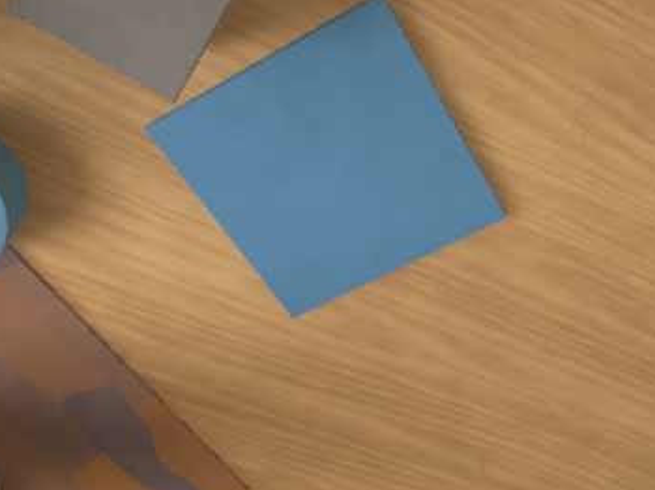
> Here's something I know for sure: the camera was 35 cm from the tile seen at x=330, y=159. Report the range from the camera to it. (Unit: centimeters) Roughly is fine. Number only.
35
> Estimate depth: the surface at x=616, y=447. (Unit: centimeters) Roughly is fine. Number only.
44
